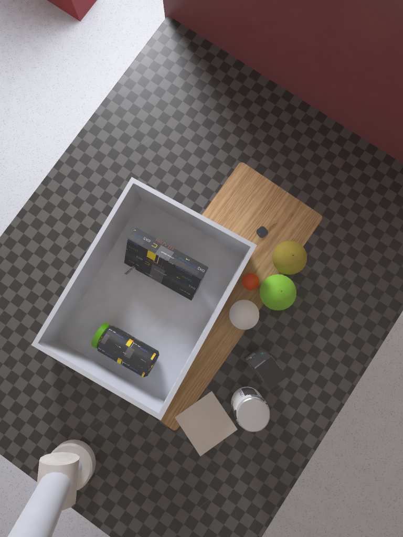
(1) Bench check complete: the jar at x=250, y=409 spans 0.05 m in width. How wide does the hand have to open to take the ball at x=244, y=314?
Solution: 0.048 m
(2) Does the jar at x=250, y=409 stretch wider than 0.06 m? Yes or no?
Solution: no
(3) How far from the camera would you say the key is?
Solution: 0.716 m
